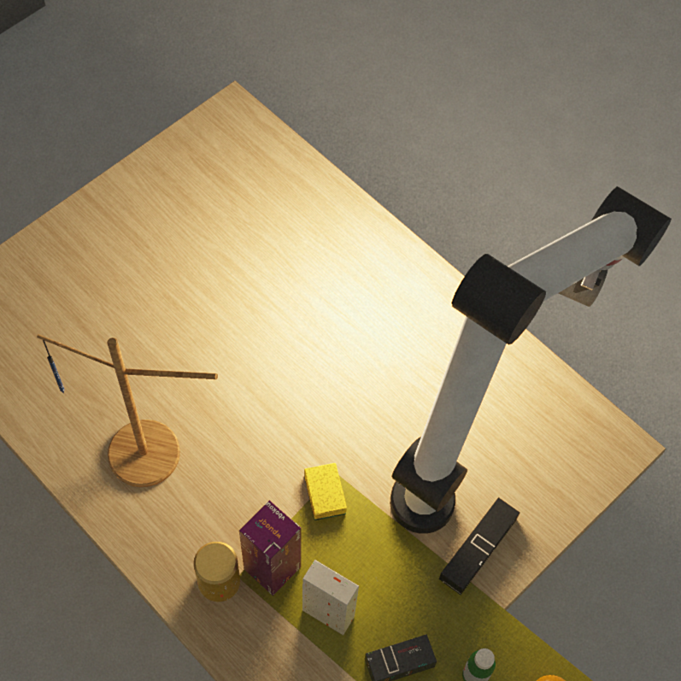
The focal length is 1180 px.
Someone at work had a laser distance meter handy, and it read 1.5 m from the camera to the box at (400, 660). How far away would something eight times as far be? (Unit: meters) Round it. 12 m
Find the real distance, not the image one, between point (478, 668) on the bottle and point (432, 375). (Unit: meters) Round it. Roughly 0.4 m
